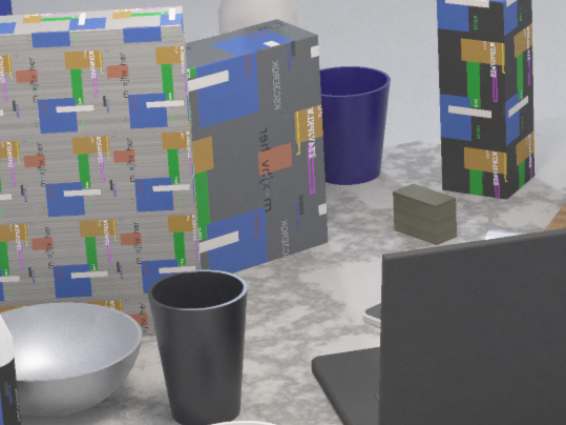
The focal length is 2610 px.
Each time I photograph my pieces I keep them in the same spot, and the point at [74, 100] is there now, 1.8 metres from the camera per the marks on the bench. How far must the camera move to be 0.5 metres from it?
1.3 metres.

